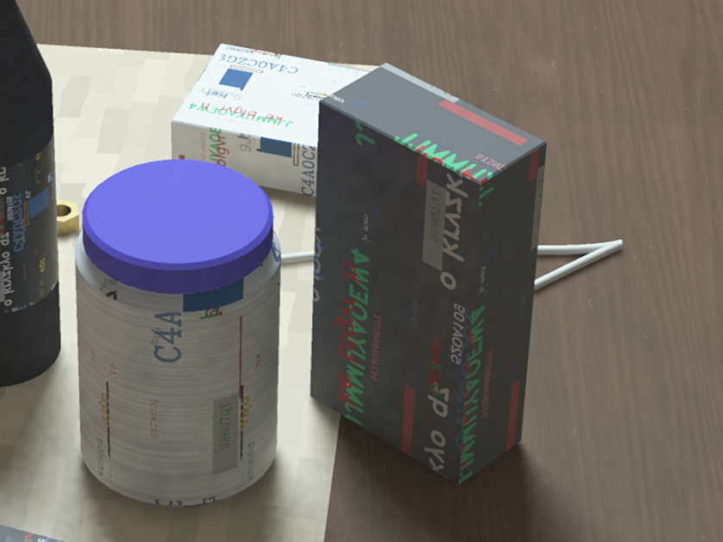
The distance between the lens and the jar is 115.8 cm.
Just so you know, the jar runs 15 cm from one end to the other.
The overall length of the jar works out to 15 cm.
